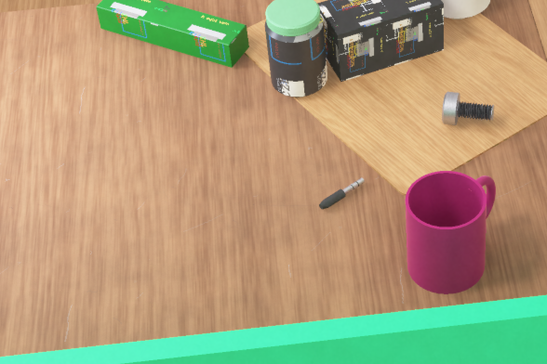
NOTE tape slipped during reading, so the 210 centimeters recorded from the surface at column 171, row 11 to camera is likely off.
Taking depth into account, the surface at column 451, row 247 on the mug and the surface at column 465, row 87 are 32 centimeters apart.
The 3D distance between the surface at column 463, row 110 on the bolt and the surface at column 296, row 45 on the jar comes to 21 centimeters.
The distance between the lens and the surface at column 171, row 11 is 172 centimeters.
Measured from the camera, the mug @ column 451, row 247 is 137 centimeters away.
